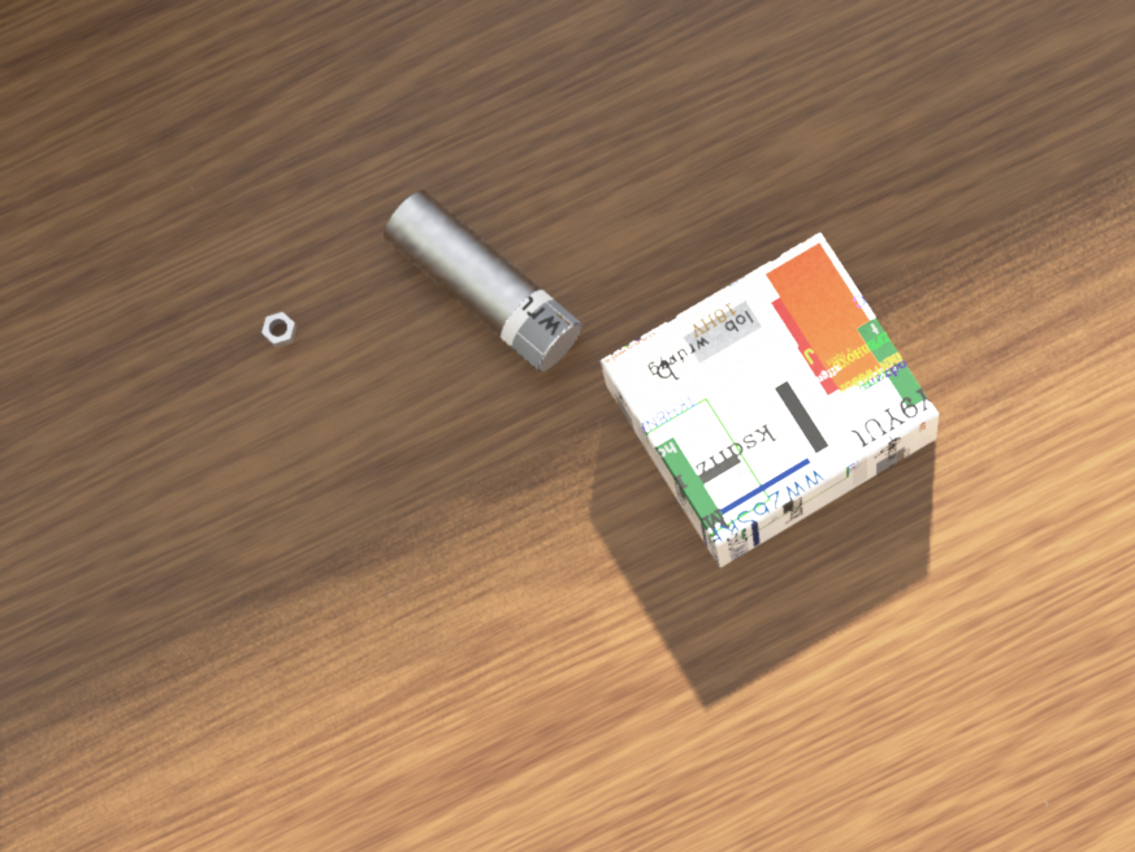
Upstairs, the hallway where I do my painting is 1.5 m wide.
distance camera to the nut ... 1.029 m
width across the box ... 0.084 m
